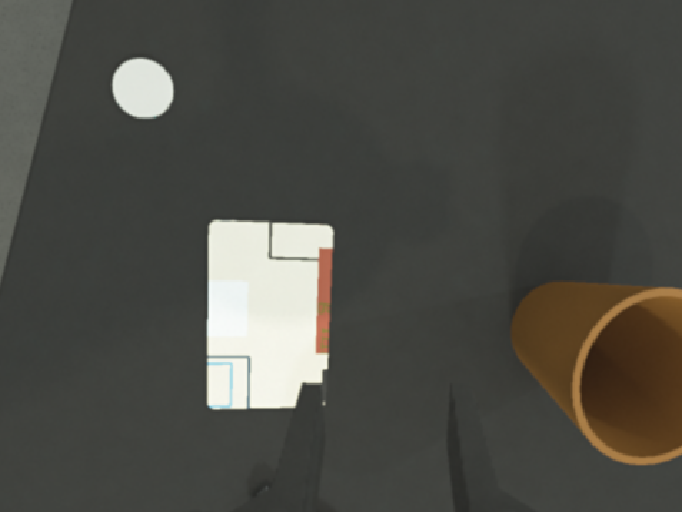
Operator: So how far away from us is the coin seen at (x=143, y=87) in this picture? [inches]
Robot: The camera is 9.8 in from the coin seen at (x=143, y=87).
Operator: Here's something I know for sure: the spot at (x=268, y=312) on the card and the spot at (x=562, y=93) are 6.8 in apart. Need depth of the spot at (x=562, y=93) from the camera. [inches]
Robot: The camera is 10.8 in from the spot at (x=562, y=93).
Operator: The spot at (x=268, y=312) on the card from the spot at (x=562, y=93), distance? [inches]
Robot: 6.8 in
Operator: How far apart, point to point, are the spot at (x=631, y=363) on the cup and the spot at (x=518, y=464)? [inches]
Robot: 3.1 in
